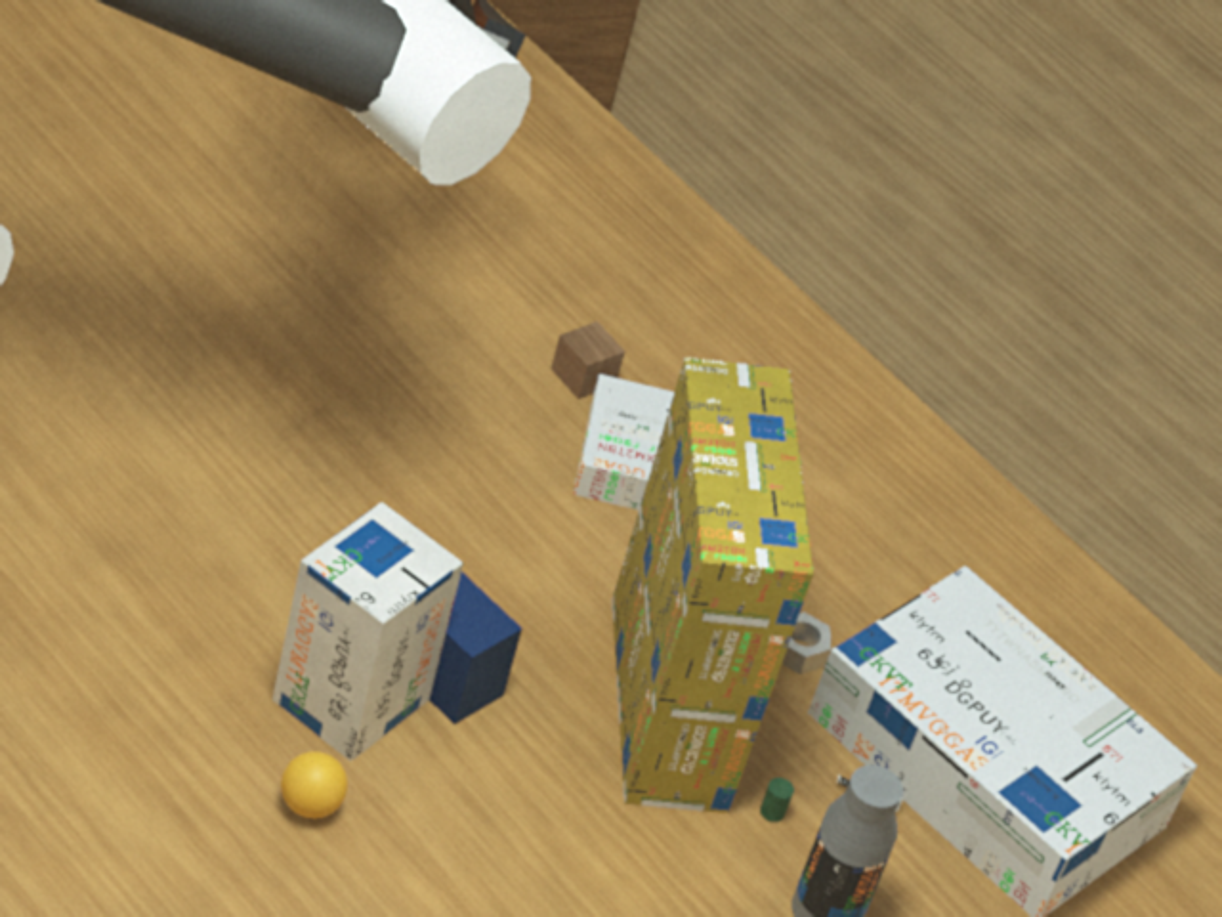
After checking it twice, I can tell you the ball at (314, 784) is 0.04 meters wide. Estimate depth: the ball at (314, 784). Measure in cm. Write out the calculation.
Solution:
Physical span = 4.0 cm (from the question)
Endpoints: (281, 784), (346, 784)
Apparent span = 346 - 281 = 65 px
Focal length ≈ 3480 px
Distance from the camera = focal length * physical span / apparent span = 3480 * 4.0 / 65 = 214.2 cm
